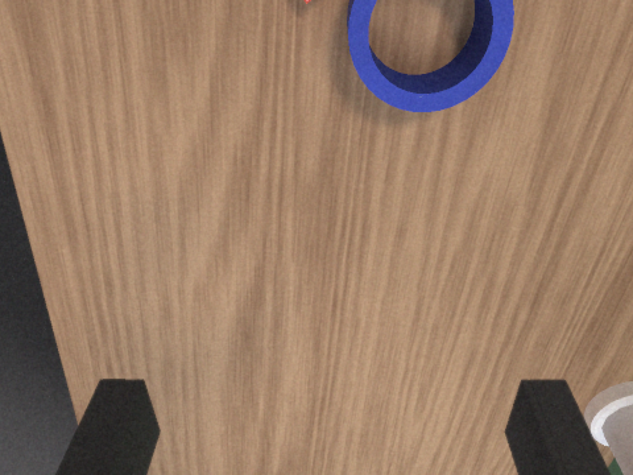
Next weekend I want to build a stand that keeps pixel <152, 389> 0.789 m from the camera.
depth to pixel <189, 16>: 0.356 m.
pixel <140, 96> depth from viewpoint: 0.387 m.
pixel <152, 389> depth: 0.562 m.
